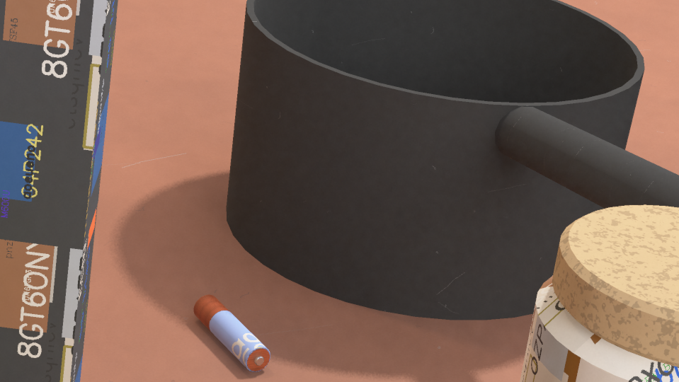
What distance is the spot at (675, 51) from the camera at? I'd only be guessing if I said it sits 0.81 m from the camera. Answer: 1.158 m
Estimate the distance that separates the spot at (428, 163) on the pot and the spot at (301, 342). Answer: 0.085 m
